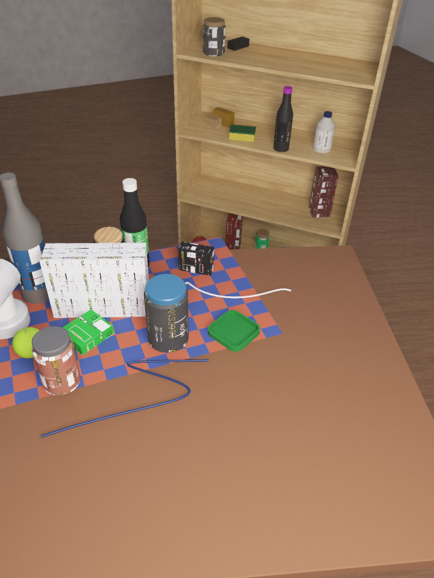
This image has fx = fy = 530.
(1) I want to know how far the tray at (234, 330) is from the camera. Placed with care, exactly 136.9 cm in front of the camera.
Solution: The tray at (234, 330) is at a depth of 136.9 cm.
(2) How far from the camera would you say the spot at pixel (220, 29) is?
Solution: The z-distance from the camera to the spot at pixel (220, 29) is 218.3 cm.
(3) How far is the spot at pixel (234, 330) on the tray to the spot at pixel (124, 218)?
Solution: The spot at pixel (234, 330) on the tray and the spot at pixel (124, 218) are 42.8 cm apart.
